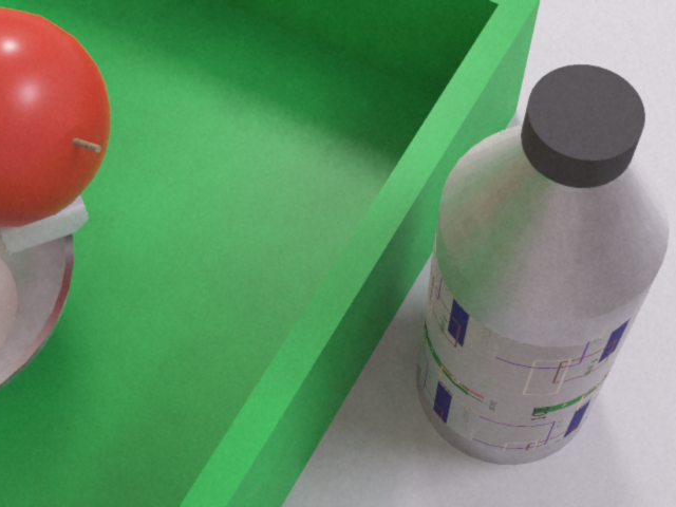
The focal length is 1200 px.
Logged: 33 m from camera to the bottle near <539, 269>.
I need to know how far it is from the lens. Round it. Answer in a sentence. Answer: 33 m can't be right. It looks like about 33 cm.
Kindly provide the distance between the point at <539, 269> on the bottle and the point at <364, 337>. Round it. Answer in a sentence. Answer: My estimate is 12 cm.
